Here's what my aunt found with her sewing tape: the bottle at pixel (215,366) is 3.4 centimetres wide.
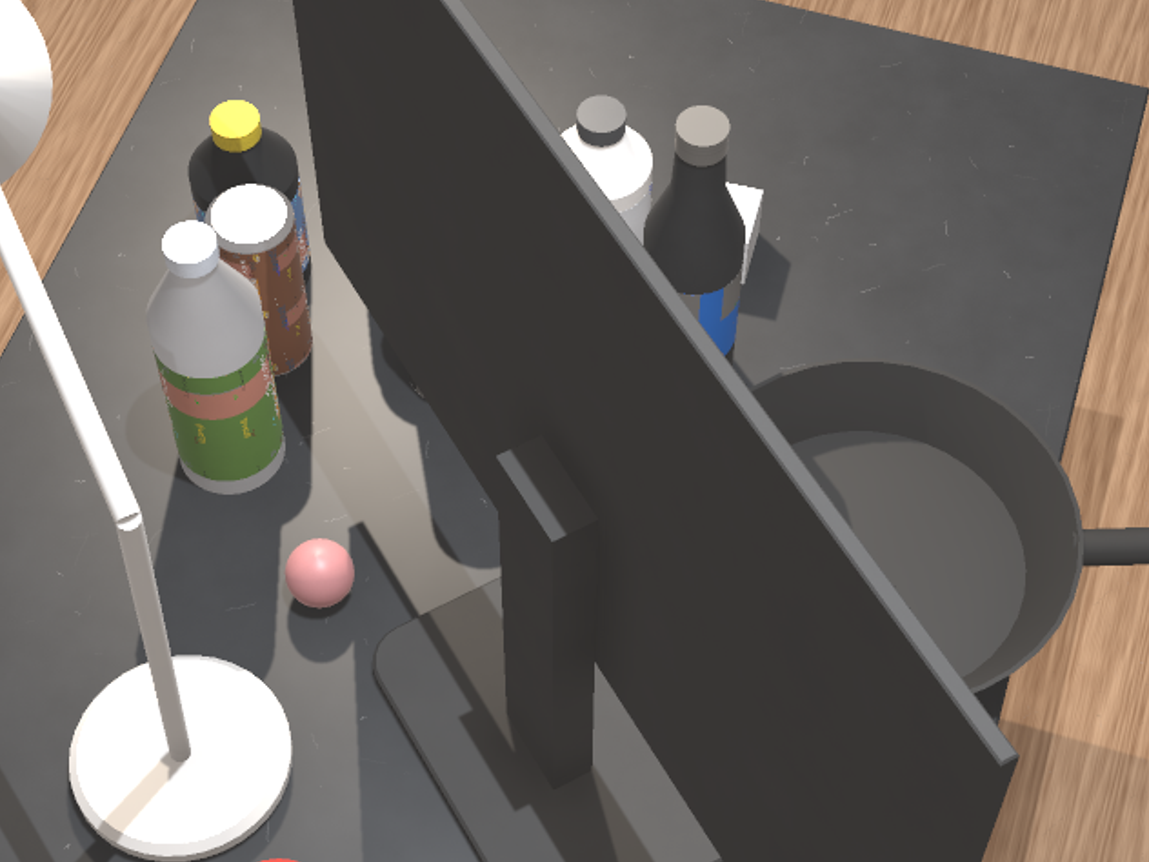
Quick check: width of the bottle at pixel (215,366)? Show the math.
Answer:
True size ~ 3.4 cm (from the question)
So the width is 3.4 cm.
